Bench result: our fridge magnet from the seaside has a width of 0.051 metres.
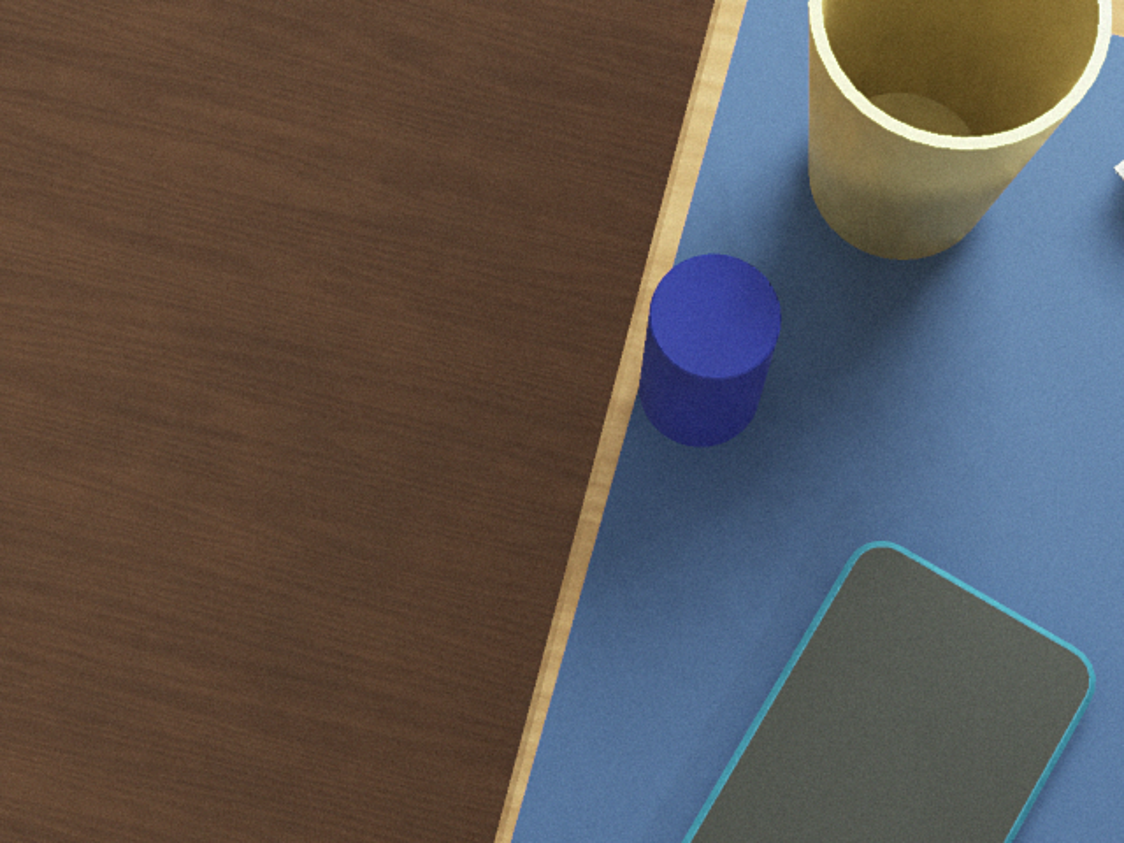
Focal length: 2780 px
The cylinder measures 0.032 metres across.
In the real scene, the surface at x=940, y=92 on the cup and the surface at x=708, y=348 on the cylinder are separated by 0.13 metres, point to point.
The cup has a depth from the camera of 0.783 metres.
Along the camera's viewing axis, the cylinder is 0.703 metres out.
